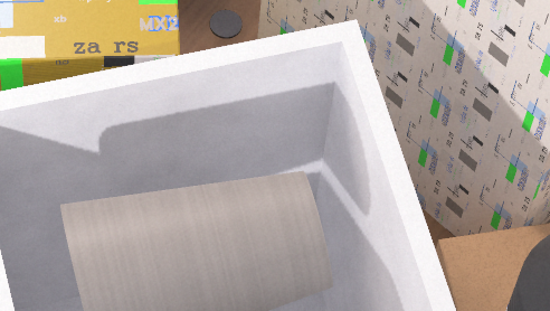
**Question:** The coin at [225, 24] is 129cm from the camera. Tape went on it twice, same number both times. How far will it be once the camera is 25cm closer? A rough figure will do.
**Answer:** Going by the figure you gave, it's 104cm.

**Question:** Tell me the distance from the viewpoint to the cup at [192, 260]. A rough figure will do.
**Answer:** In camera coordinates, the cup at [192, 260] has a depth of 97cm.

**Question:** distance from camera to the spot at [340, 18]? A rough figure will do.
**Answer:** The spot at [340, 18] has a depth from the camera of 117cm.

